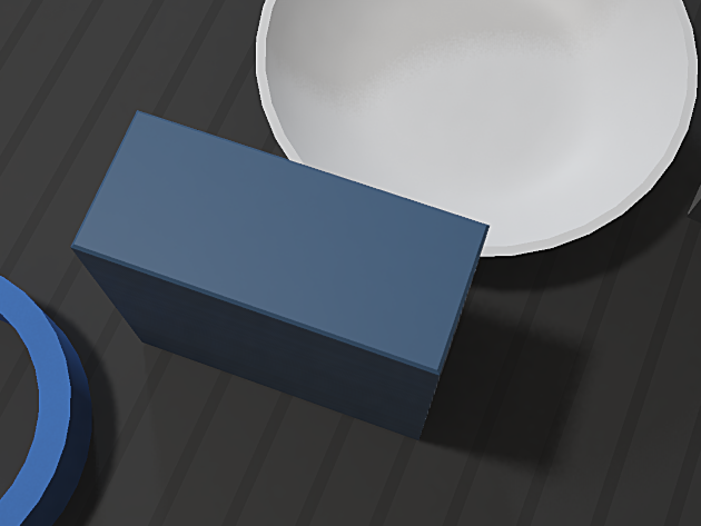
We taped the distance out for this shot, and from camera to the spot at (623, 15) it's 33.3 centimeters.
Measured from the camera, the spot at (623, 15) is 33.3 centimeters away.
